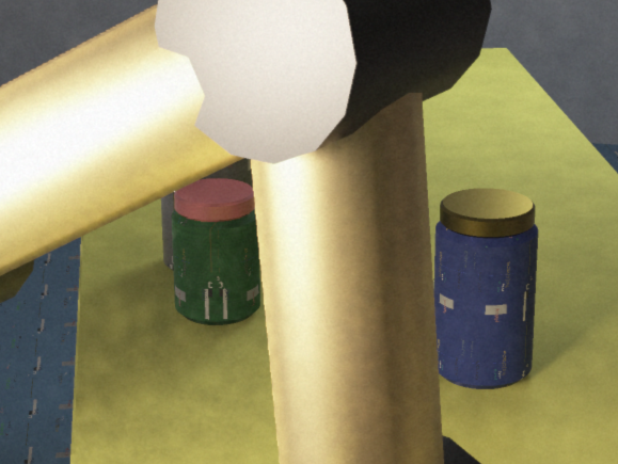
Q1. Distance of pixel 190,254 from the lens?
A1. 1.298 m

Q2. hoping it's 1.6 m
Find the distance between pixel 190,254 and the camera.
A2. 1.298 m

